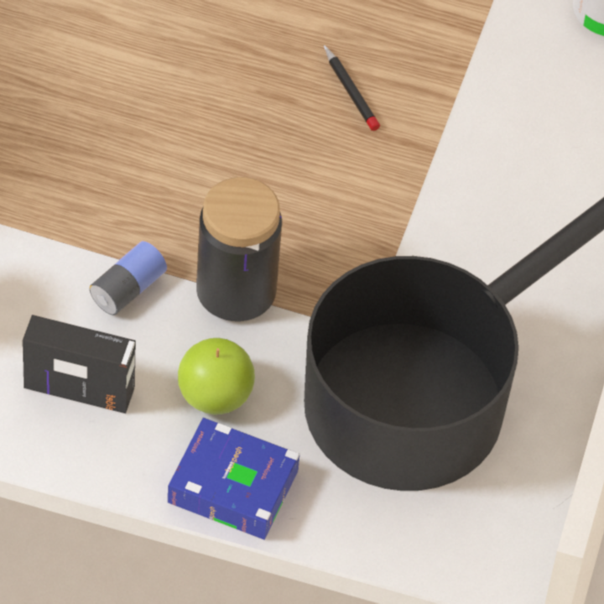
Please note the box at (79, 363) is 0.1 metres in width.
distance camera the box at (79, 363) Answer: about 2.87 metres
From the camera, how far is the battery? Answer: about 2.96 metres
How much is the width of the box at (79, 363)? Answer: 0.1 metres
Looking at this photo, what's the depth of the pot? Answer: about 2.95 metres
